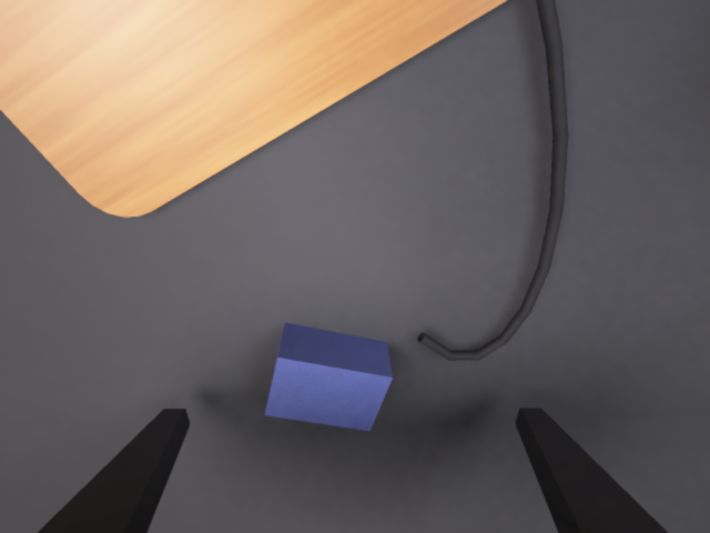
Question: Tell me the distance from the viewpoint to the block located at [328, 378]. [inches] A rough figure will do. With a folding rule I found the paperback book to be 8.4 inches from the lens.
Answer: 4 inches

